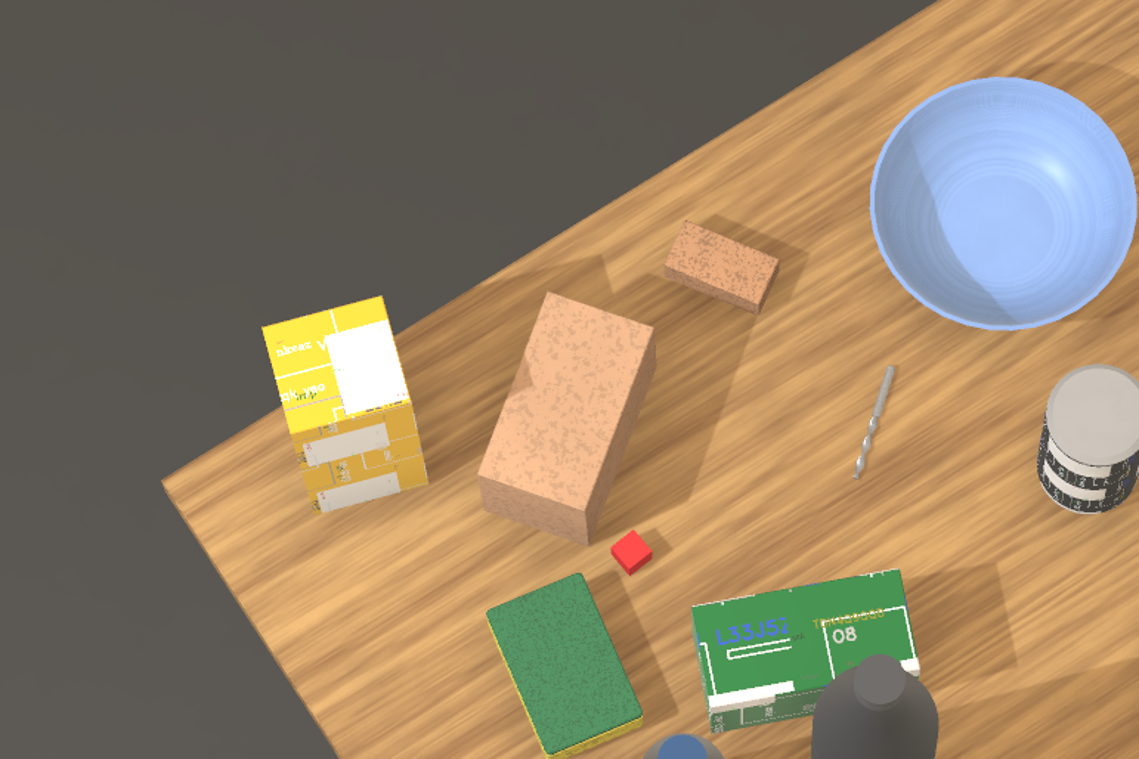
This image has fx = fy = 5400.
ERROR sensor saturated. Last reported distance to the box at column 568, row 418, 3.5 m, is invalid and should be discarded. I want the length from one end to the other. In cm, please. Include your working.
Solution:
Distance: about 342.6 cm
Edges: (527, 525), (607, 312)
Span in the image = sqrt((607 - 527)^2 + (525 - 312)^2) = 228 px
Physical span = distance * span in the image / focal length = 342.6 * 228 / 5400 = 14.5 cm
